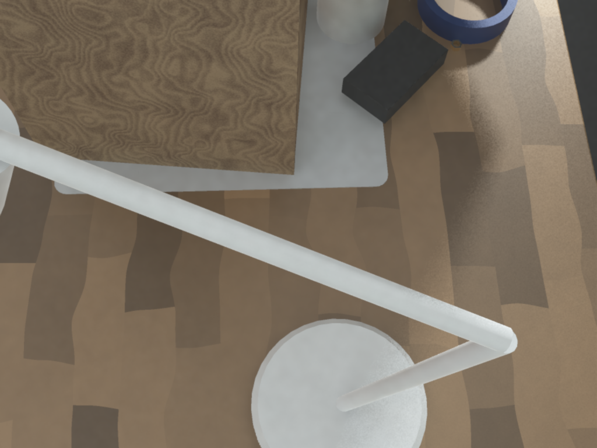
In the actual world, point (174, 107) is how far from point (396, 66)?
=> Looks like 22.1cm.
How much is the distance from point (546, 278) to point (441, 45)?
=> Estimated: 23.5cm.
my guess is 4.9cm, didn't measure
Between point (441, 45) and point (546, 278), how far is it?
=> My estimate is 23.5cm.
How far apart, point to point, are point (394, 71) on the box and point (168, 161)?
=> Approximately 22cm.
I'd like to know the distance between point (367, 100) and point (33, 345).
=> Around 35.2cm.
